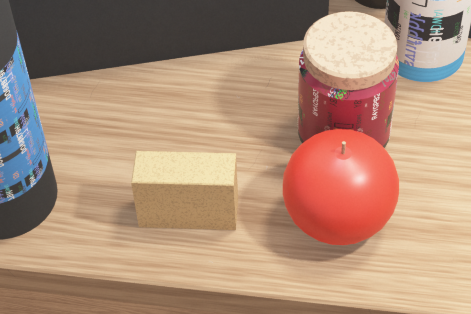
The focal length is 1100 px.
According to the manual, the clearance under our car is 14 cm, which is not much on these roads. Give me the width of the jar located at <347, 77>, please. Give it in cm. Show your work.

Depth ≈ 74.1 cm
Opposite edges: (299, 75), (397, 81)
Size in pixels = sqrt((397 - 299)^2 + (81 - 75)^2) = 98 px
True size = depth * size in pixels / focal length = 74.1 * 98 / 1100 = 6.6 cm
